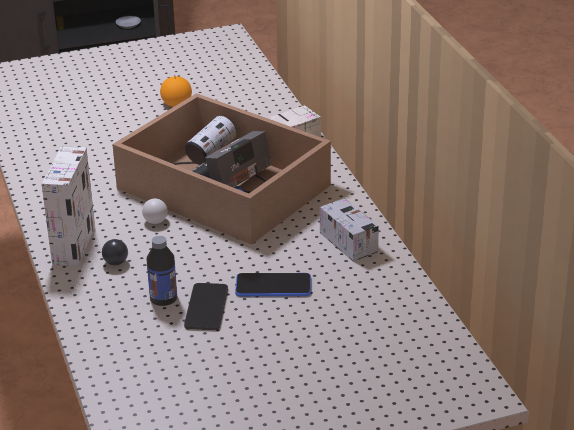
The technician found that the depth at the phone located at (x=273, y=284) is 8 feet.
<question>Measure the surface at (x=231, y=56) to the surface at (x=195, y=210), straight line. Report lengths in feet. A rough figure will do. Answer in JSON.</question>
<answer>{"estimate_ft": 2}</answer>
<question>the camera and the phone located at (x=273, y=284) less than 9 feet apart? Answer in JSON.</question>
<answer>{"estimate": true}</answer>
